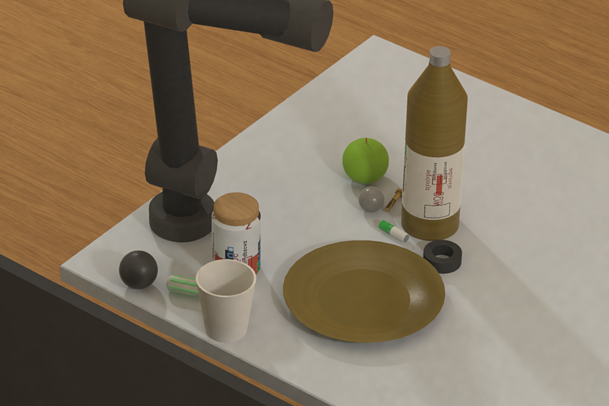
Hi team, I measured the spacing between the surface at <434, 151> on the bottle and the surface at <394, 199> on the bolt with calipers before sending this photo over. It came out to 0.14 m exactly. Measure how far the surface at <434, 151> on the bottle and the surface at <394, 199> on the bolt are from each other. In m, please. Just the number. 0.14
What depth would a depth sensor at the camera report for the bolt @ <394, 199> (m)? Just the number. 2.85
